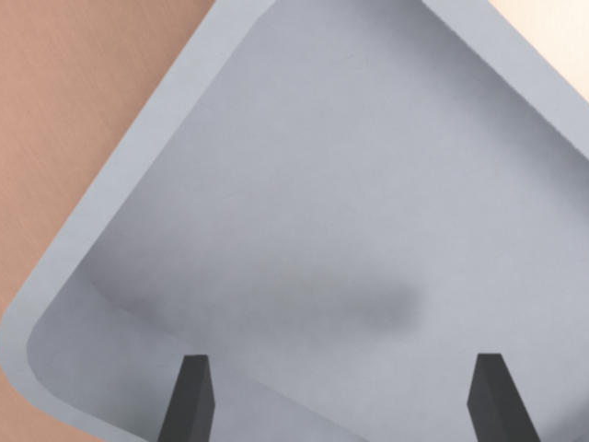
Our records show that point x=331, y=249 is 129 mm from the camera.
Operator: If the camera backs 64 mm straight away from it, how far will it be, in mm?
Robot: It works out to 193 mm.
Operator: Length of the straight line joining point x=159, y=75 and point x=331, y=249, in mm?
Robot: It comes to 54 mm.
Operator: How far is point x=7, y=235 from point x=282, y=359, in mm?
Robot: 75 mm
